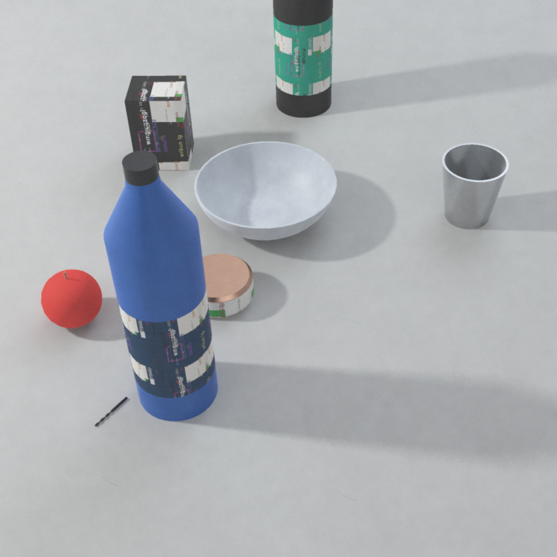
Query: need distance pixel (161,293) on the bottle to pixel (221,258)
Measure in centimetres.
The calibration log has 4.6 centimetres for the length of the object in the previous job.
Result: 27.2 cm
